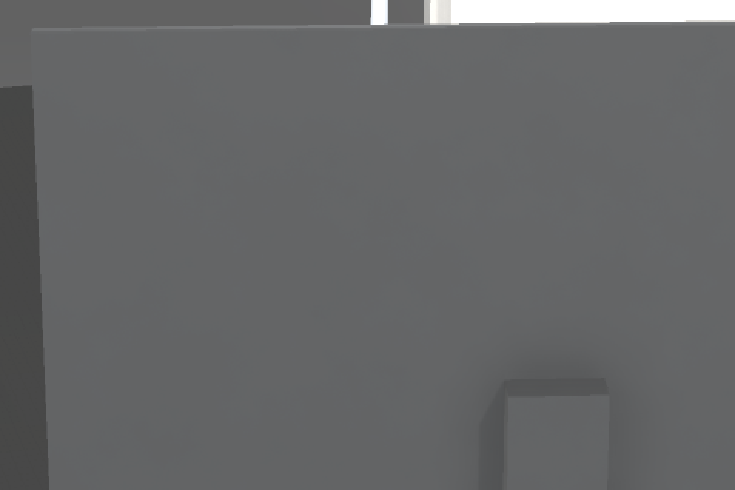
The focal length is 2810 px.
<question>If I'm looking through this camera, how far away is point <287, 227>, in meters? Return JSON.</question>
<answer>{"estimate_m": 1.51}</answer>
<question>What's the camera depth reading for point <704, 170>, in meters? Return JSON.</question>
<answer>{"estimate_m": 1.51}</answer>
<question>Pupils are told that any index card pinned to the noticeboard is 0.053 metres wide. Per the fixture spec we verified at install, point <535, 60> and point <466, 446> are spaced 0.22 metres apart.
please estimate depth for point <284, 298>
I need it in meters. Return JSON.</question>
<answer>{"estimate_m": 1.5}</answer>
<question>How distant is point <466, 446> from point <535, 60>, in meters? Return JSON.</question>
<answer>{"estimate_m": 0.22}</answer>
